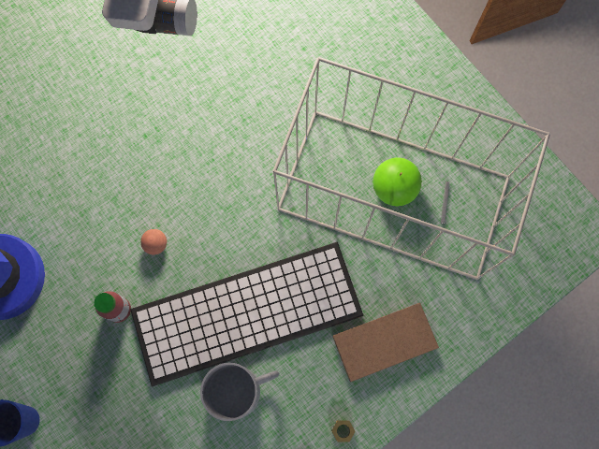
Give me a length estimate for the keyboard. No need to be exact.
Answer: The overall length of the keyboard works out to 36 cm.
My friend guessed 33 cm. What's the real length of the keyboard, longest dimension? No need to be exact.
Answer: The true length of the keyboard, not its pixel size, is 36 cm.
